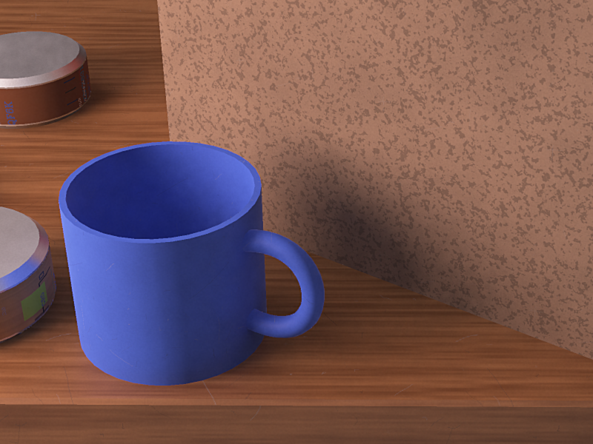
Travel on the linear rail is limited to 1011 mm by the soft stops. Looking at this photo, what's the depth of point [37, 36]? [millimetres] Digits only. 774
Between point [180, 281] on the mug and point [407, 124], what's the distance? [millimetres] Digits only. 129
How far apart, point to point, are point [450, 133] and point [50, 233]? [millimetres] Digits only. 237
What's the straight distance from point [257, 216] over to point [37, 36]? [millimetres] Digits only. 333
